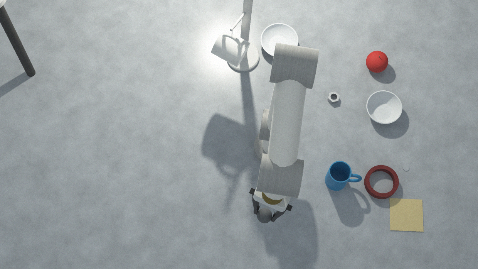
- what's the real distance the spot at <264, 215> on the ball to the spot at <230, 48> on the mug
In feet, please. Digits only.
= 1.6
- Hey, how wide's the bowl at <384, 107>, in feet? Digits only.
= 0.4
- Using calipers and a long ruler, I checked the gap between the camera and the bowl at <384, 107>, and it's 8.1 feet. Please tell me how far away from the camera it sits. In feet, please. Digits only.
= 8.1
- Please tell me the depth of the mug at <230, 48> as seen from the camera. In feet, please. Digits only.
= 7.4
